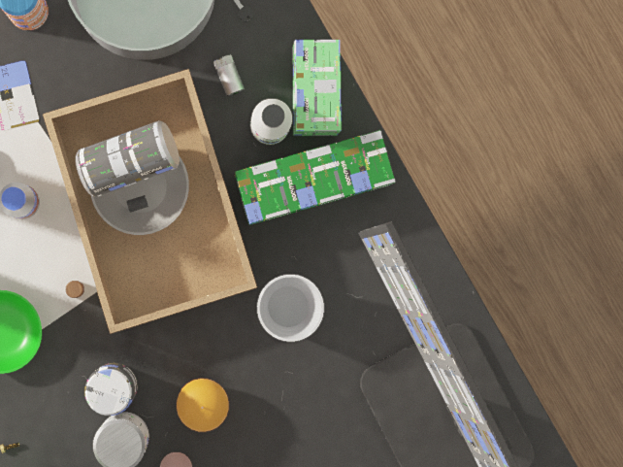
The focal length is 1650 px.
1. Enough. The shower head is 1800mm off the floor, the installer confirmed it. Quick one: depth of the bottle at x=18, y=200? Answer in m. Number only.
2.13
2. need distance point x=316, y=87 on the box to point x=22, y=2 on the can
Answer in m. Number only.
0.4
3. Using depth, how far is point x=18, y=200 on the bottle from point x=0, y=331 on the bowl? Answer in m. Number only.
0.2
